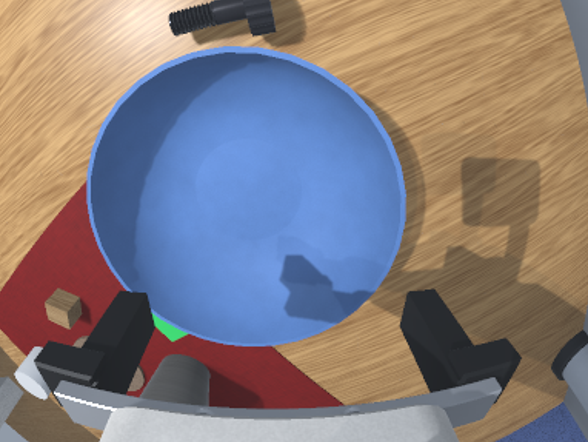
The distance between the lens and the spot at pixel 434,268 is 255 millimeters.
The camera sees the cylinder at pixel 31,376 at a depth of 267 millimeters.
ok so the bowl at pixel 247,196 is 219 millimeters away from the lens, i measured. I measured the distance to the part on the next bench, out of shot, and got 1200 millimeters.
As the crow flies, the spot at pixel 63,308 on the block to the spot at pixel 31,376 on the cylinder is 140 millimeters.
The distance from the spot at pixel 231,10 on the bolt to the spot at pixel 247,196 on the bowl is 120 millimeters.
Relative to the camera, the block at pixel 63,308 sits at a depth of 245 millimeters.
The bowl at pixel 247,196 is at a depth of 219 millimeters.
